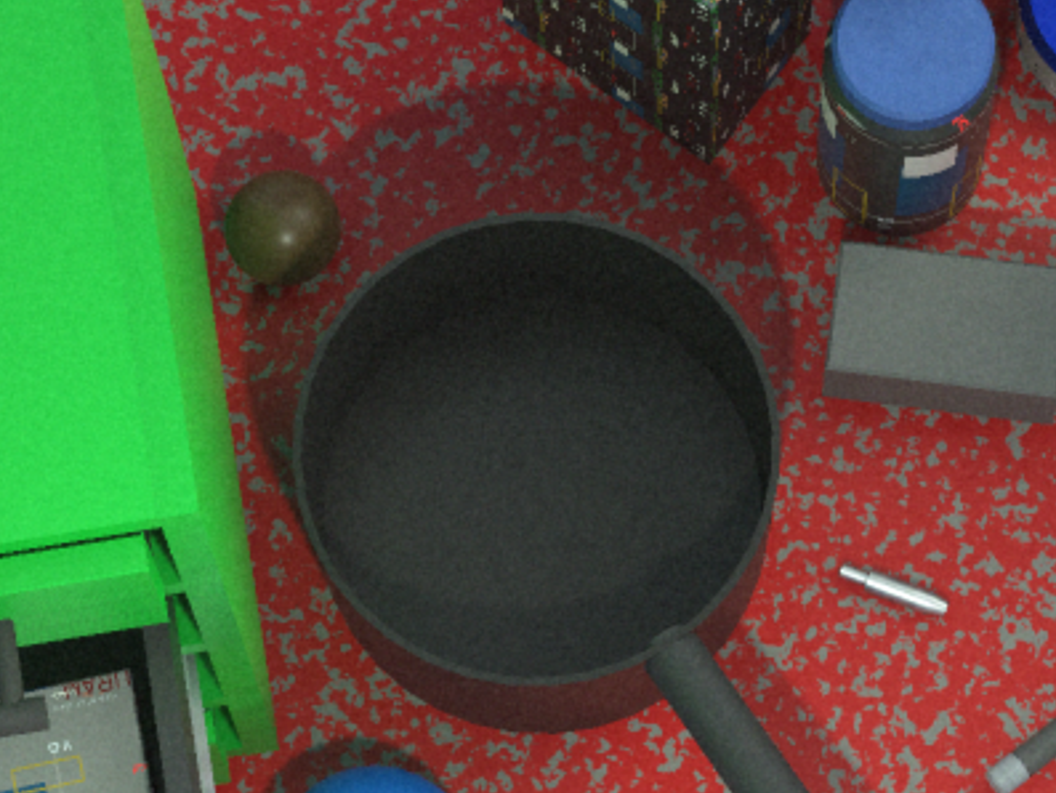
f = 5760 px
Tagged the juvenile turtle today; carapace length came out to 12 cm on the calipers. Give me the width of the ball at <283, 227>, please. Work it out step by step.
Depth ≈ 208.7 cm
Endpoints: (224, 228), (339, 228)
Apparent span = 339 − 224 = 115 px
Actual span = depth × apparent span / focal length = 208.7 × 115 / 5760 = 4.2 cm
